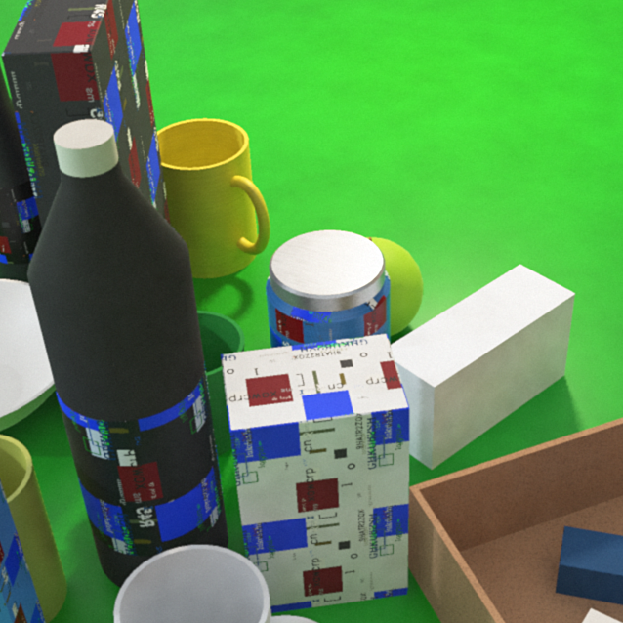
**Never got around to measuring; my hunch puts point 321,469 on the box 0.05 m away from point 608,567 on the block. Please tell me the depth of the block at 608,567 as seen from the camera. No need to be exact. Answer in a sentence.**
The camera is separated from the block at 608,567 by 0.69 m.

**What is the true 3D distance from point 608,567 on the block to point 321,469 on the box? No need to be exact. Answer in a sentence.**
A straight line from point 608,567 on the block to point 321,469 on the box would be 0.2 m long.

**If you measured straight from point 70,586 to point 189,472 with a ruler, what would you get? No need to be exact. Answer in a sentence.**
Taking depth into account, point 70,586 and point 189,472 are 0.13 m apart.

